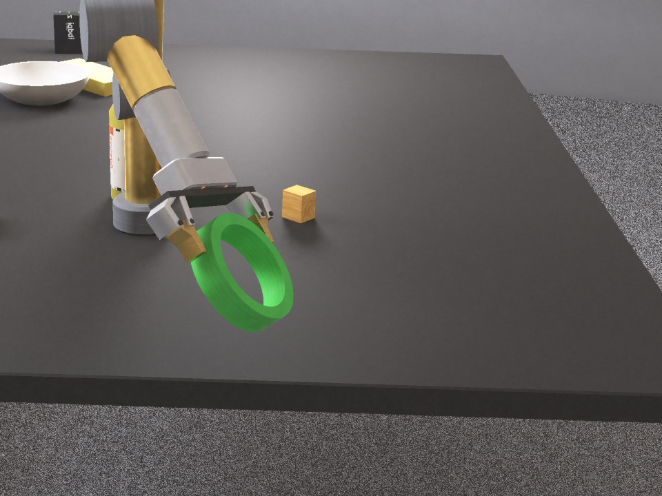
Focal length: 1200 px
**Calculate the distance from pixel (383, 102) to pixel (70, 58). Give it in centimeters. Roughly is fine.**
~58 centimeters

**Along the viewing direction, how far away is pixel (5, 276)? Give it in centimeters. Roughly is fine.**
~123 centimeters

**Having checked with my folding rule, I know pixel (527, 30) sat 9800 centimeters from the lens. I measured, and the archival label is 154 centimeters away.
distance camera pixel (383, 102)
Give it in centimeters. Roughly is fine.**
~193 centimeters

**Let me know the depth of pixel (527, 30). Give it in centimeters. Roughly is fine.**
I think there's been a mix-up: it looks like 493 centimeters, not 9800 centimeters.

